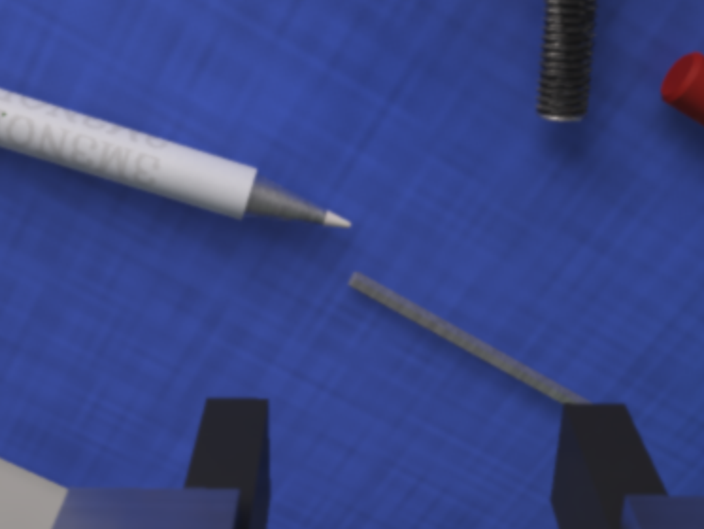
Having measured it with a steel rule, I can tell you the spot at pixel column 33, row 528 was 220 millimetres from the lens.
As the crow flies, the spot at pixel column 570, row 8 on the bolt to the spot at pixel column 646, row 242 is 54 millimetres.
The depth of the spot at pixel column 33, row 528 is 220 millimetres.
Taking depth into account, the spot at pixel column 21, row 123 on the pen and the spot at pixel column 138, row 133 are 21 millimetres apart.
